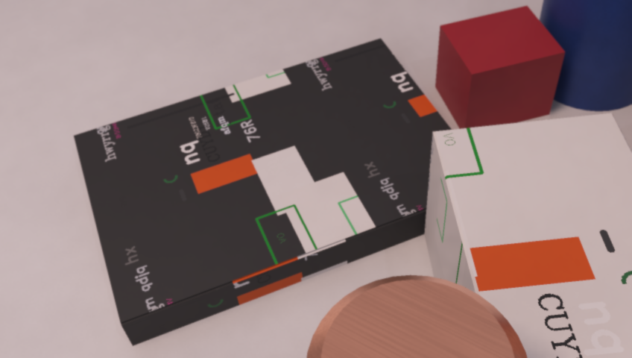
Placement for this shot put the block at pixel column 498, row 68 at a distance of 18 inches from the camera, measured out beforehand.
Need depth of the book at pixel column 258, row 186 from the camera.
17.6 inches
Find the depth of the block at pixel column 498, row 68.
18 inches
